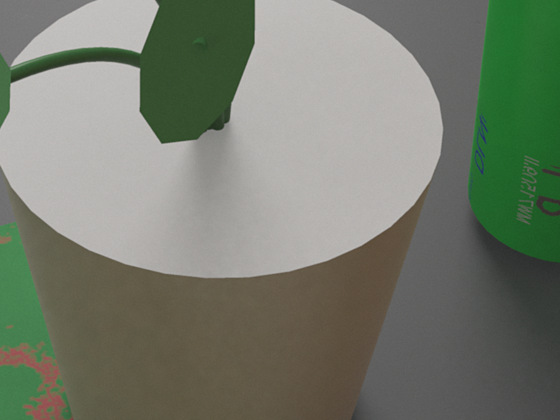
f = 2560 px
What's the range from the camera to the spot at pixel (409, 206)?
70.2 cm
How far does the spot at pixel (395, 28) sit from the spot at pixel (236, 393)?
25 cm
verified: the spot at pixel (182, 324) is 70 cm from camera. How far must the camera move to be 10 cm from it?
60 cm
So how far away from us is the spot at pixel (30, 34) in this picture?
93.2 cm
